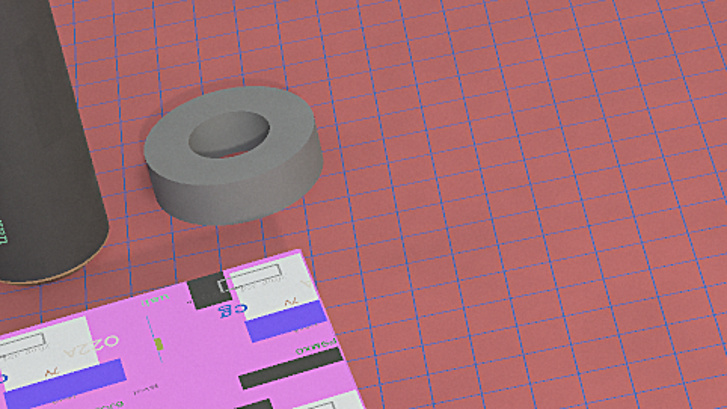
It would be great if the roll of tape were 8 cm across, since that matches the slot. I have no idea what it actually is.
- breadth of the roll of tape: 7 cm.
